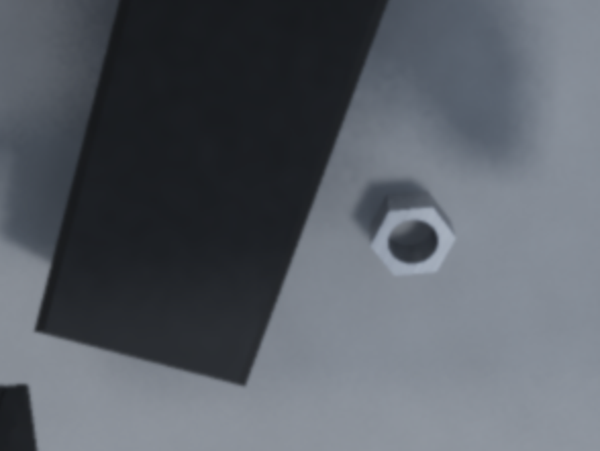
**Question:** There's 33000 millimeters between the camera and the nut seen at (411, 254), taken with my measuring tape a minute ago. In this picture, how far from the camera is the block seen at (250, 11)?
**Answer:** around 114 millimeters

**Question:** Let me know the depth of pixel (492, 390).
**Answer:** around 159 millimeters

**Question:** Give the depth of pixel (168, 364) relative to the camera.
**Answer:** around 135 millimeters

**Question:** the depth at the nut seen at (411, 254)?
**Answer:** I think there's been a mix-up: it looks like 145 millimeters, not 33000 millimeters.

